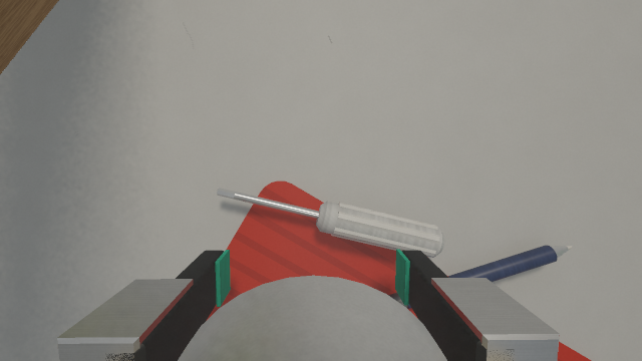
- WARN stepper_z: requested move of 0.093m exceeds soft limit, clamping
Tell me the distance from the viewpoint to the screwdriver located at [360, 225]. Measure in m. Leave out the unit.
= 0.172
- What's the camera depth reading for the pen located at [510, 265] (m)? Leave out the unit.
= 0.188
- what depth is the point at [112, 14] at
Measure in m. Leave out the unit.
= 0.179
